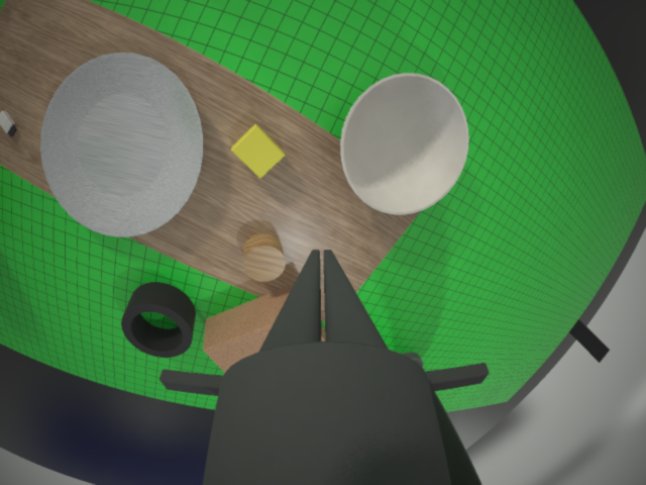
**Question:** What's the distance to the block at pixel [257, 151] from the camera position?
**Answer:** 304 mm

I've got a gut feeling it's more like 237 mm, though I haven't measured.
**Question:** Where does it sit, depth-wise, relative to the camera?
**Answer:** 304 mm

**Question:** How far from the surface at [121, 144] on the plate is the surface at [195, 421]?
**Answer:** 2061 mm

